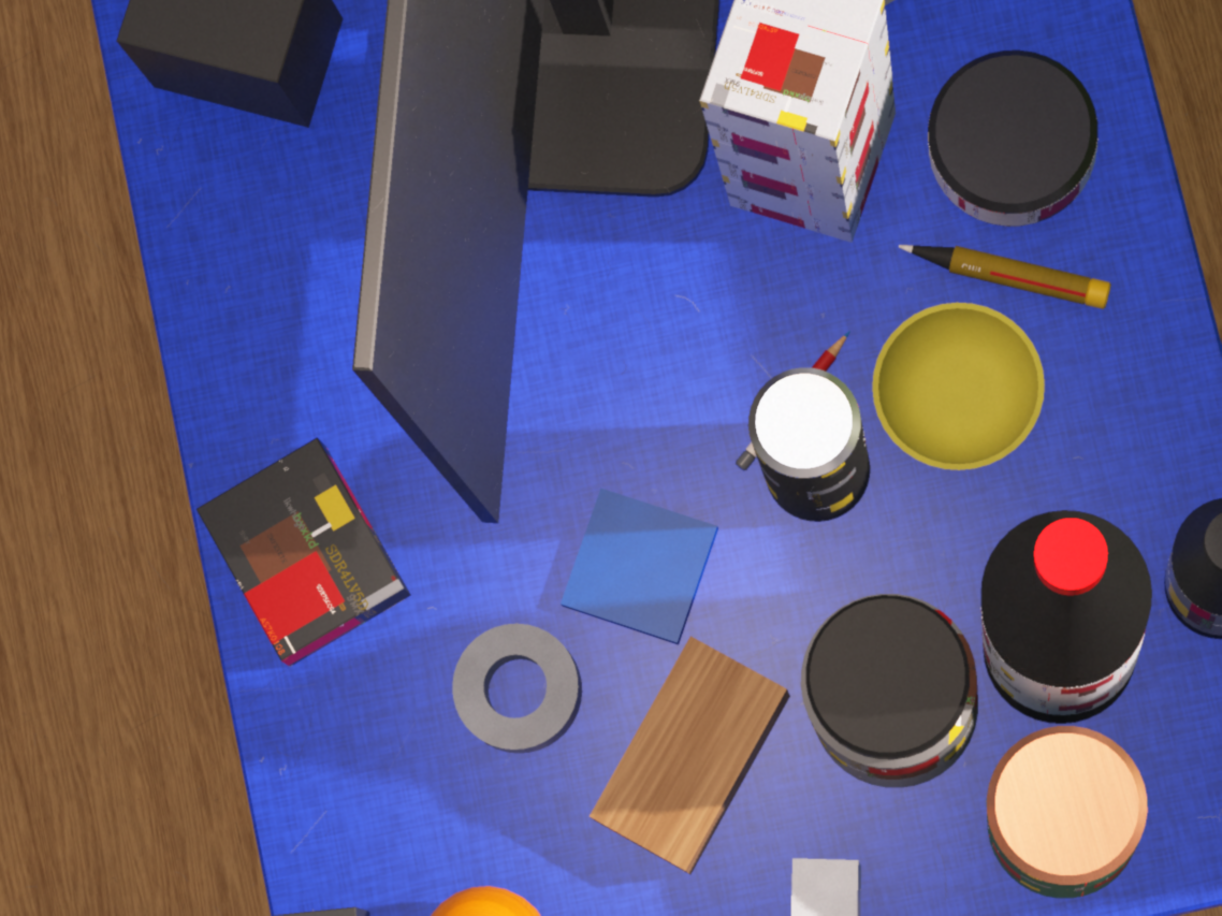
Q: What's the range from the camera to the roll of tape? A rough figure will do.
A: Approx. 1.8 metres
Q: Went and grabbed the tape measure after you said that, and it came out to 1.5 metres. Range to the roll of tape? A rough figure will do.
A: 1.5 metres
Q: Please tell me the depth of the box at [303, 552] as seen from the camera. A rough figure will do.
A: Approx. 1.5 metres
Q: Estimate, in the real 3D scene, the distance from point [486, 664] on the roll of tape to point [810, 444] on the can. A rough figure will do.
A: Approx. 0.2 metres
